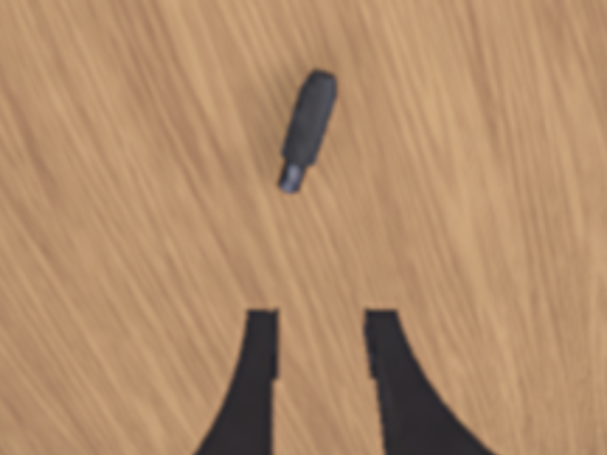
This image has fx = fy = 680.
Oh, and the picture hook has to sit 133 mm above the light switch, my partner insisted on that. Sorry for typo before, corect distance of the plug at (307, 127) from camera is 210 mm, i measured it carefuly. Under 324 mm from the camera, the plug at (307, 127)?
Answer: yes
